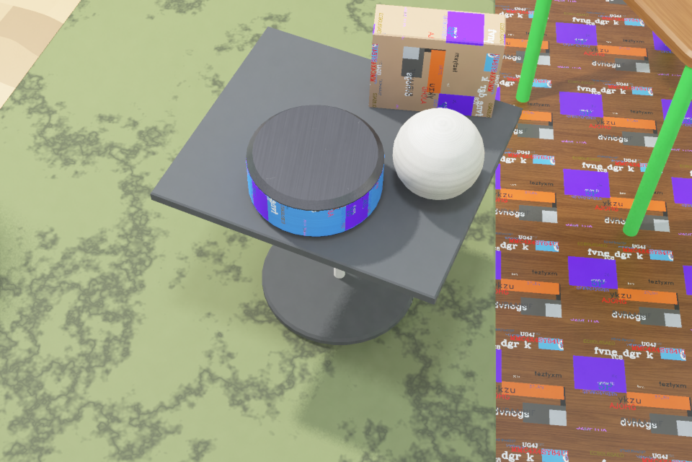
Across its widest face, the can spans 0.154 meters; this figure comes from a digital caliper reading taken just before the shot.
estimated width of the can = 0.154 meters.
